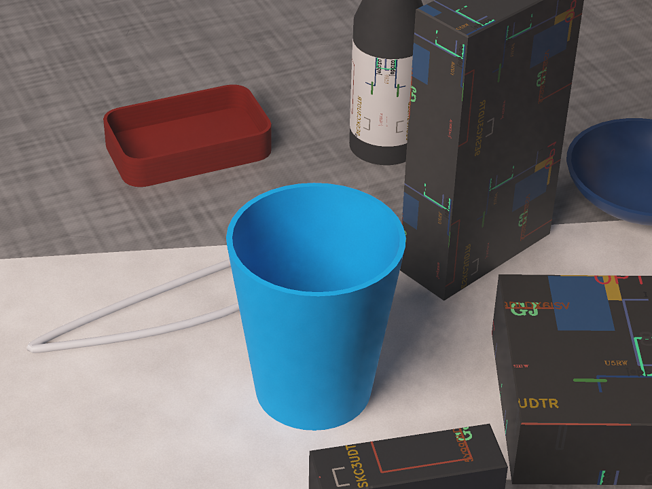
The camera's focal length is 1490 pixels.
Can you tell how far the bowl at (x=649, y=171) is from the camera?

959 mm.

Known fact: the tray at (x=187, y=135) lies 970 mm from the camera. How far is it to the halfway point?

485 mm.

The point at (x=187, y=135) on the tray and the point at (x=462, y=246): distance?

225 mm.

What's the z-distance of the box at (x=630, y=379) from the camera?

742 mm.

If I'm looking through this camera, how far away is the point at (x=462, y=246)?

837 mm.

